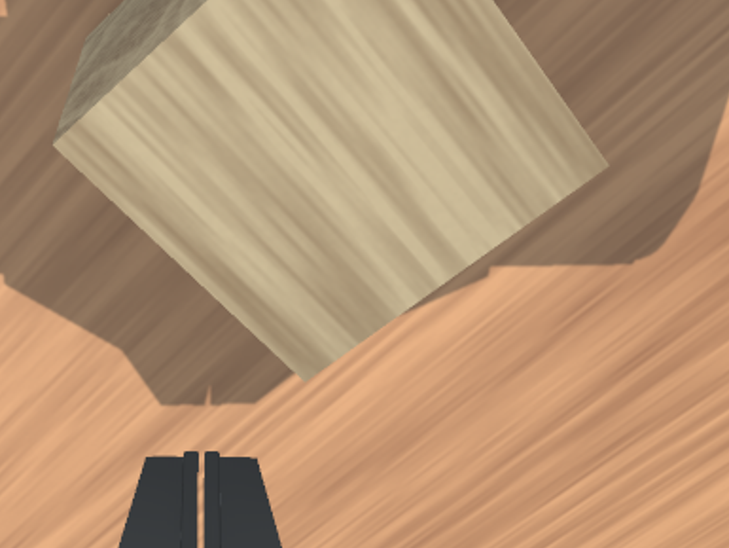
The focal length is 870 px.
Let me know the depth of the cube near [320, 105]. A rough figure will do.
0.07 m
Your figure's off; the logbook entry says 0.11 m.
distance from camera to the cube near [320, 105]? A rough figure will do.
0.11 m
